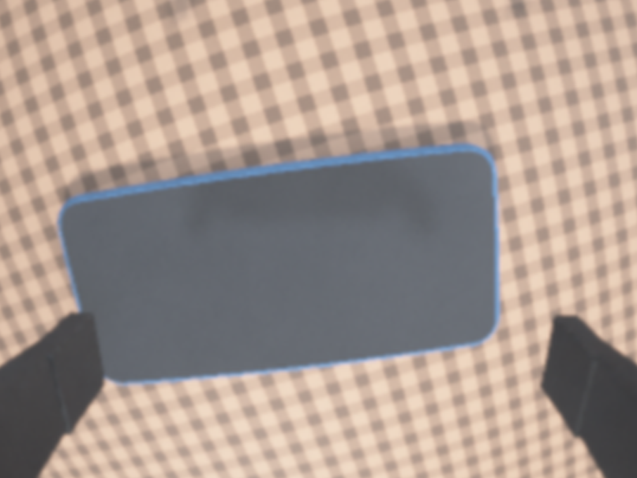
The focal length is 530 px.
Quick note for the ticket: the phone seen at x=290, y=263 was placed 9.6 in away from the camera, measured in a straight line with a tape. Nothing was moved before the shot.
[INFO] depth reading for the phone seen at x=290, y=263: 9.6 in
